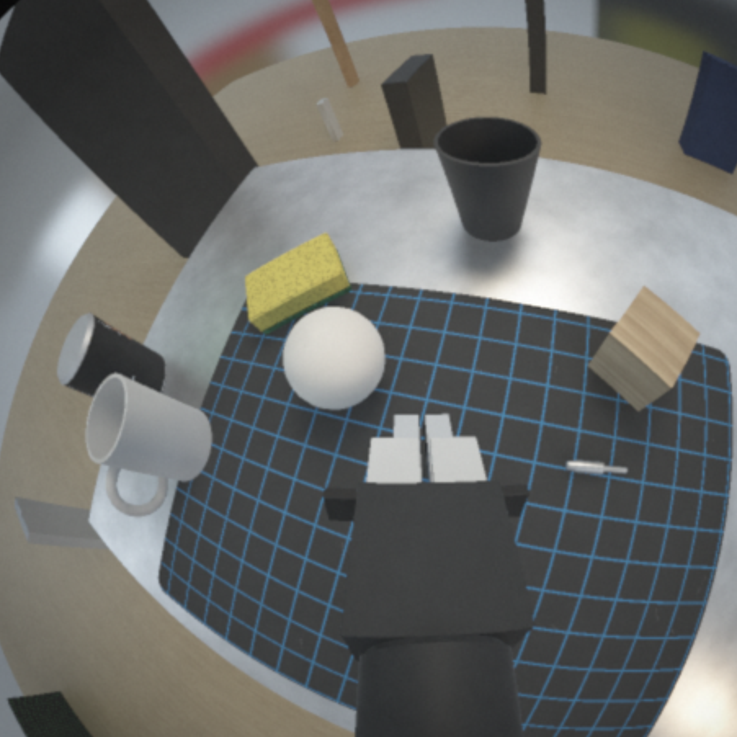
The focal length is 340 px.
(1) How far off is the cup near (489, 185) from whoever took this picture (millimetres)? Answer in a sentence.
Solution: The depth of the cup near (489, 185) is 199 mm.
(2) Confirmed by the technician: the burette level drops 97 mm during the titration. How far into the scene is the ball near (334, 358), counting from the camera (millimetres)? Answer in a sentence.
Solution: Along the camera's viewing axis, the ball near (334, 358) is 188 mm out.
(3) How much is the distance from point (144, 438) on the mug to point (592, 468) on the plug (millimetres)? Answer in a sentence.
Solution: The direct distance between point (144, 438) on the mug and point (592, 468) on the plug works out to 301 mm.
